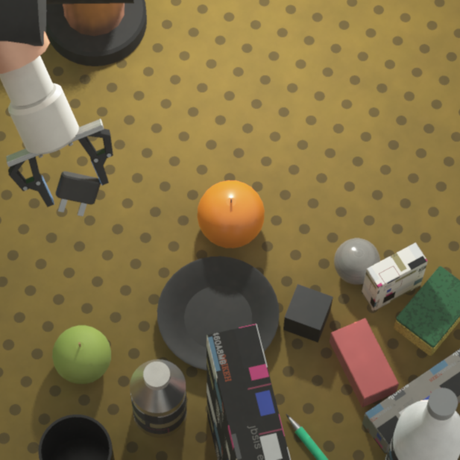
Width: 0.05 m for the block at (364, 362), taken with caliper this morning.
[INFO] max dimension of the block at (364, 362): 0.09 m
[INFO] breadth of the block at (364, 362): 0.05 m
